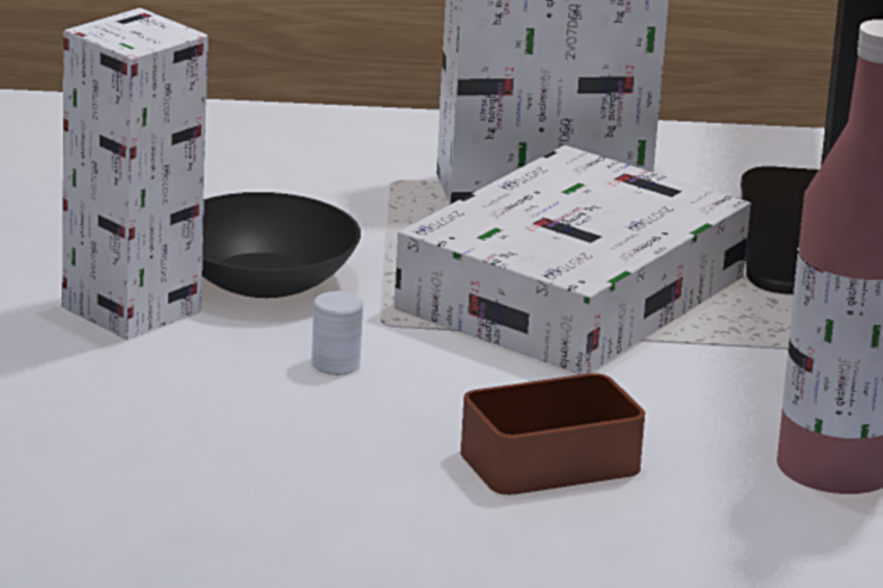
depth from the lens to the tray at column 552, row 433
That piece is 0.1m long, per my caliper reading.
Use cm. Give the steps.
Real size ≈ 10.0 cm (your figure)
Opposite edges: (461, 446), (644, 421)
Apparent size = √((644 − 461)² + (446 − 421)²) = 185 px
Focal length ≈ 3170 px
Depth = focal length × real size / apparent size = 3170 × 10.0 / 185 = 171.4 cm
